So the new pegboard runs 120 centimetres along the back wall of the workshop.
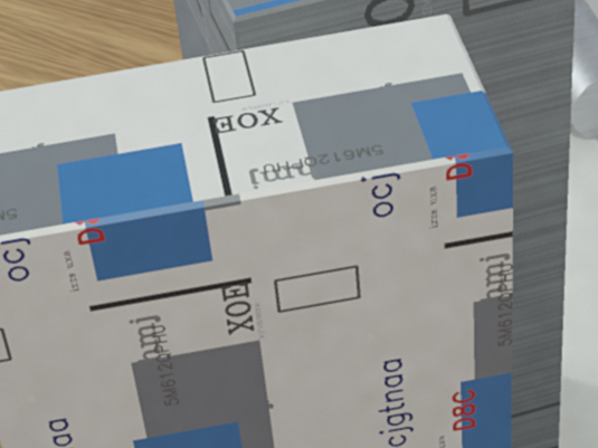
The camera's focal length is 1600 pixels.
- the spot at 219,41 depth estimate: 33.1 centimetres
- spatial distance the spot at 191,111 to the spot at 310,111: 2 centimetres
